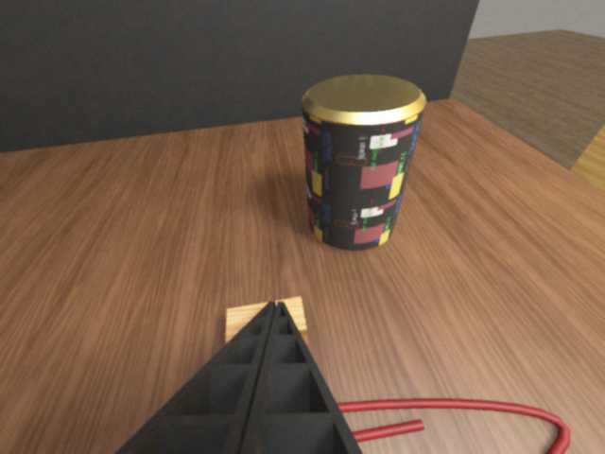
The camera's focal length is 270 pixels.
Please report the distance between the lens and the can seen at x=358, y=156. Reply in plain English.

The can seen at x=358, y=156 sits 151 mm from the camera.

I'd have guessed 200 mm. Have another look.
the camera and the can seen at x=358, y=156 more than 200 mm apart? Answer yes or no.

no

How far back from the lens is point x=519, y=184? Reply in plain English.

Point x=519, y=184 has a depth from the camera of 262 mm.

